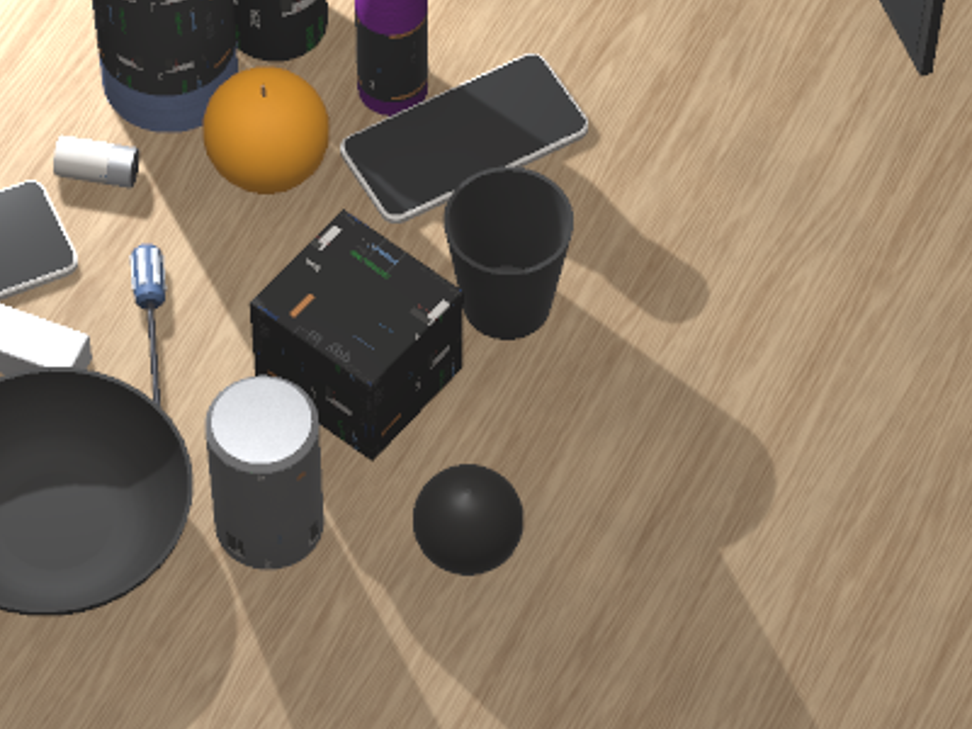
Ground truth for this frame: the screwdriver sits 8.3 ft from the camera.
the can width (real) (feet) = 0.2
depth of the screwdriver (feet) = 8.3
